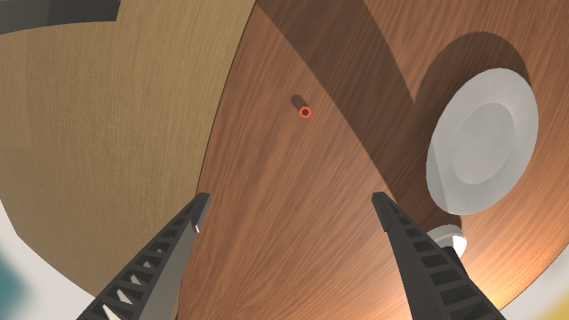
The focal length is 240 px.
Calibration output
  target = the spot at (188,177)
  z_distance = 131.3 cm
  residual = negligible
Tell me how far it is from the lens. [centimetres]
131.3 cm.
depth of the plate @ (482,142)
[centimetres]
20.2 cm.
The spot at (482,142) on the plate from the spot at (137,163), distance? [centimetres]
158.4 cm.
